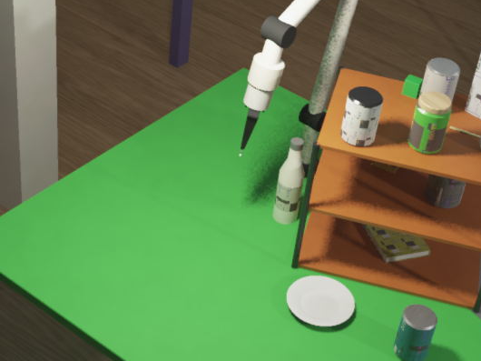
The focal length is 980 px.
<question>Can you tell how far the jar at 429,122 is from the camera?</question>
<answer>About 2.03 metres.</answer>
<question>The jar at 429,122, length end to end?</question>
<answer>0.13 metres, roughly.</answer>
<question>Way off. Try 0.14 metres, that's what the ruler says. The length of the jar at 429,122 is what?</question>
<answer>0.14 metres, going by the figure you gave.</answer>
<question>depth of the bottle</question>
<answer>The camera is 2.46 metres from the bottle.</answer>
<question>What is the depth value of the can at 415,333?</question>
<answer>2.15 metres.</answer>
